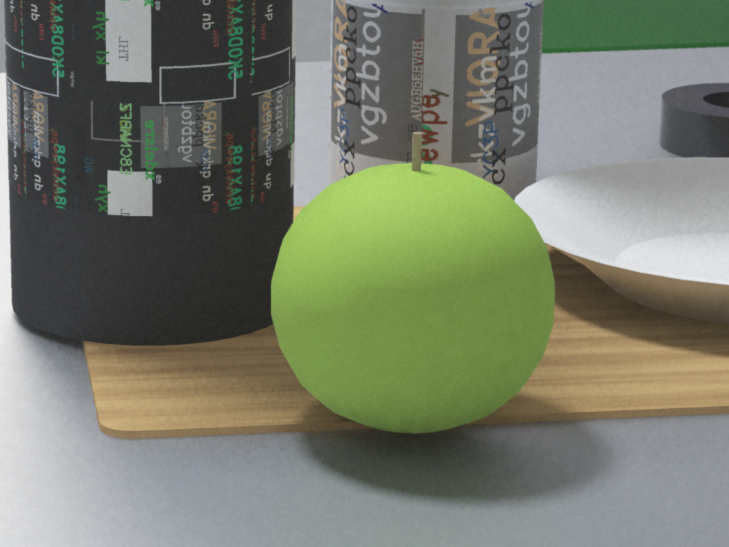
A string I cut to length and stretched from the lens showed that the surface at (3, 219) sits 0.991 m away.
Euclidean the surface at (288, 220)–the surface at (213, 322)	0.049 m
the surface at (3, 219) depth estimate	0.991 m
